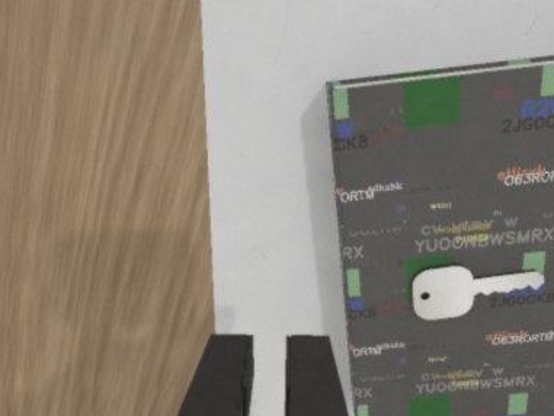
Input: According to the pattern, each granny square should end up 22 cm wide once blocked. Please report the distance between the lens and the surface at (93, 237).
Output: 20.2 cm
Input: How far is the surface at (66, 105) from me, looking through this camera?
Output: 18 cm
